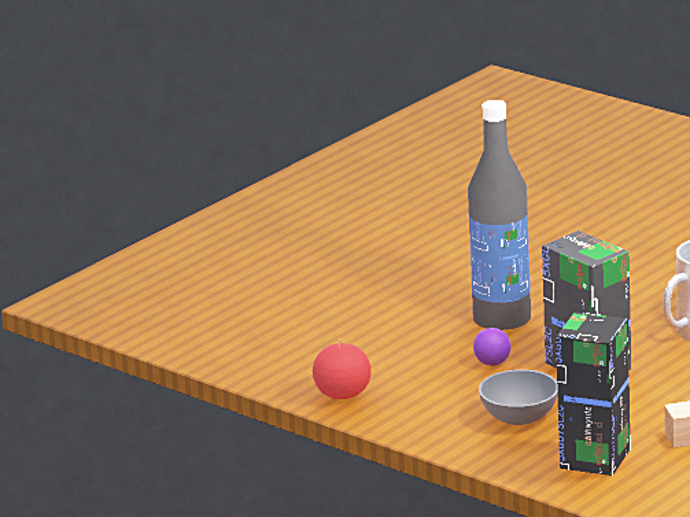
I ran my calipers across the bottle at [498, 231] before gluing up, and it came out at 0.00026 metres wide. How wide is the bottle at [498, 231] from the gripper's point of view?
That 0.00026 metres doesn't fit this picture. I'd estimate 0.07 metres.

